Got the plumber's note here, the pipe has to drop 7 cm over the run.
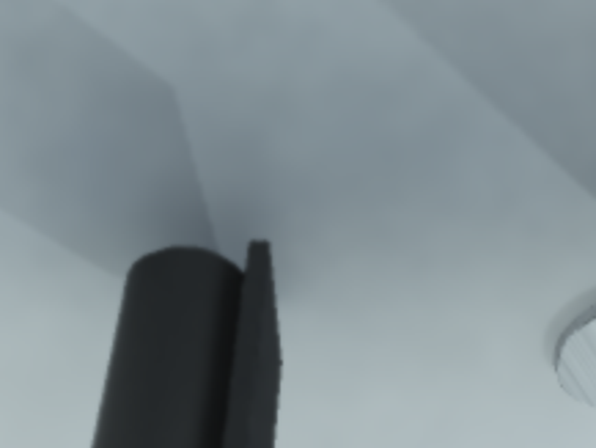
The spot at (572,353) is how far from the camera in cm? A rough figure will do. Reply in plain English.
The camera is 15 cm from the spot at (572,353).

